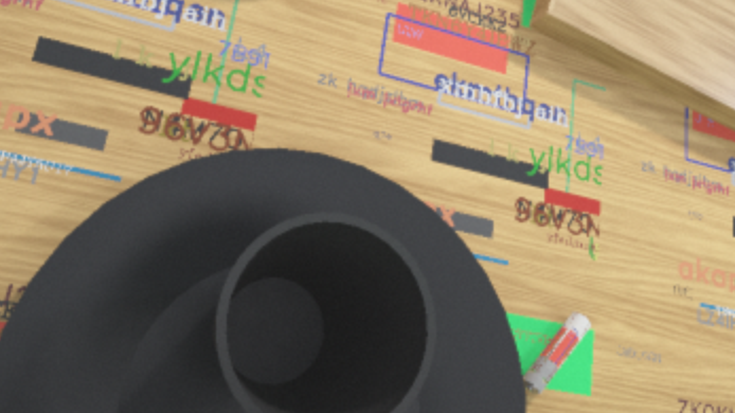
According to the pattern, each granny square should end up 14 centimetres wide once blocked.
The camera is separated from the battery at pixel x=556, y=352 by 34 centimetres.
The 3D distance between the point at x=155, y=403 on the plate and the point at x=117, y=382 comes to 1.7 centimetres.
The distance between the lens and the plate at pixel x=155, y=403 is 28.4 centimetres.
